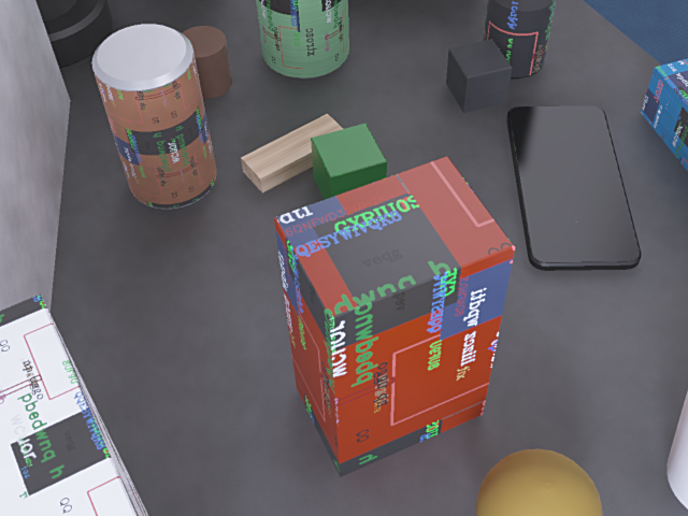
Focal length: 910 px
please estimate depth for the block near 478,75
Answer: It's about 703 mm away.
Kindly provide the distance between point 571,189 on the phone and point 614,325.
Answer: Roughly 115 mm.
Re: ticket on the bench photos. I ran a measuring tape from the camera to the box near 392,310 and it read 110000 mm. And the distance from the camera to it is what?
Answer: About 427 mm, going by the photo. Is 110000 mm a typo?
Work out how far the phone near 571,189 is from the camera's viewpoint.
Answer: Maybe 666 mm.
